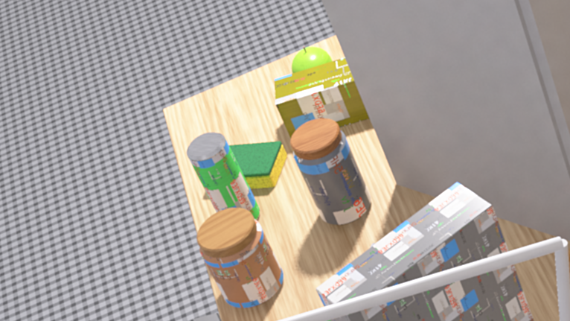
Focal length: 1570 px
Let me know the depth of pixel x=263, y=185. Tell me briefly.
Pixel x=263, y=185 sits 2.1 m from the camera.
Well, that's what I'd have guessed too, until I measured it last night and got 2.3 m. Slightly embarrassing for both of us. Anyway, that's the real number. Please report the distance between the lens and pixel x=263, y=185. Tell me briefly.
The camera is separated from pixel x=263, y=185 by 2.3 m.
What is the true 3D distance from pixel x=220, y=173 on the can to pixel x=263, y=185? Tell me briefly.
Pixel x=220, y=173 on the can and pixel x=263, y=185 are 0.13 m apart.
